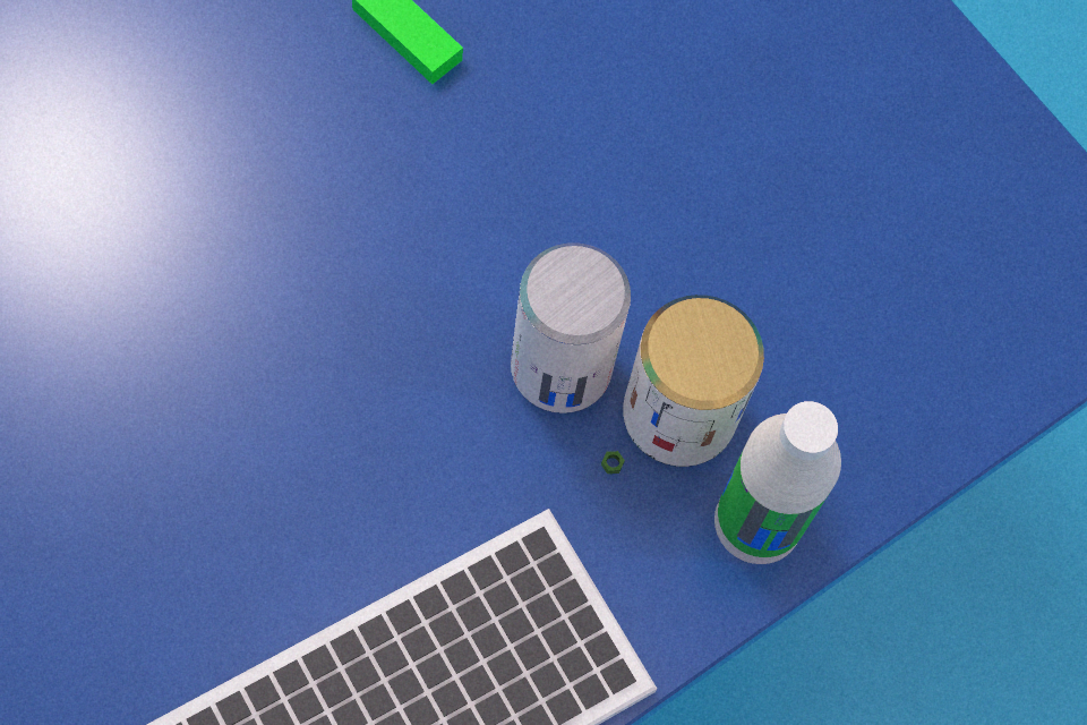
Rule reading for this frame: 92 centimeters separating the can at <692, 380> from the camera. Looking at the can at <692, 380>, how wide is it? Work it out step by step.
Distance ≈ 92.0 cm (as stated)
Opposite edges: (634, 361), (748, 399)
Size in the image = √((748 - 634)² + (399 - 361)²) = 120 px
Focal length ≈ 1890 px
True size = distance × size in the image / focal length = 92.0 × 120 / 1890 = 5.8 cm
